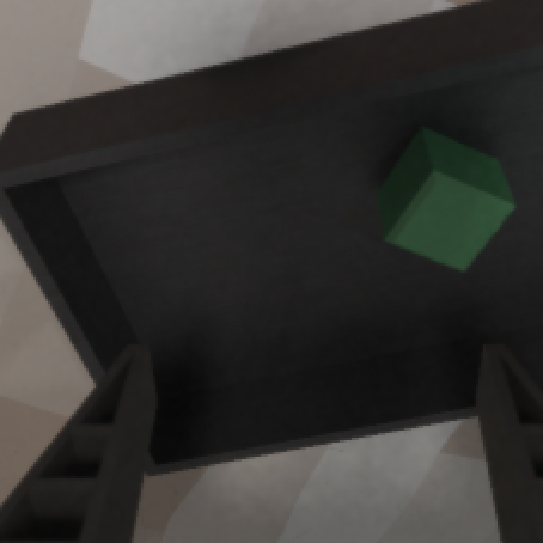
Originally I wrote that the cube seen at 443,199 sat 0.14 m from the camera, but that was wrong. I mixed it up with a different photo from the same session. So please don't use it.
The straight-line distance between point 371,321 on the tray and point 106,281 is 0.071 m.
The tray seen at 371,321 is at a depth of 0.225 m.
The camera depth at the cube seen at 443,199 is 0.173 m.
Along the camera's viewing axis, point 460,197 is 0.172 m out.
